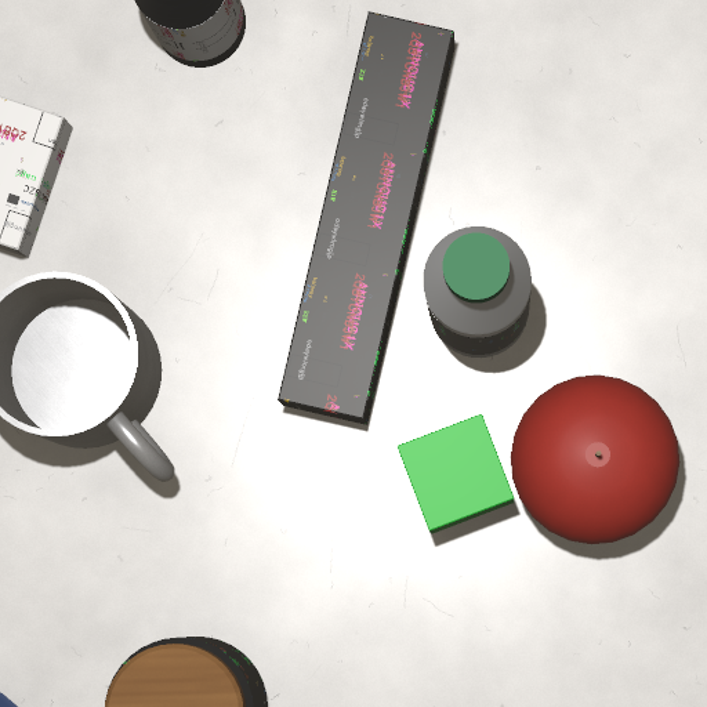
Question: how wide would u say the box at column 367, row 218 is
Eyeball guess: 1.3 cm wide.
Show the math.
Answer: Distance ≈ 120.5 cm
Endpoints: (322, 207), (412, 228)
Span in pixels = √((412 - 322)² + (228 - 207)²) = 92 px
Focal length ≈ 2450 px
Actual span = distance × span in pixels / focal length = 120.5 × 92 / 2450 = 4.5 cm
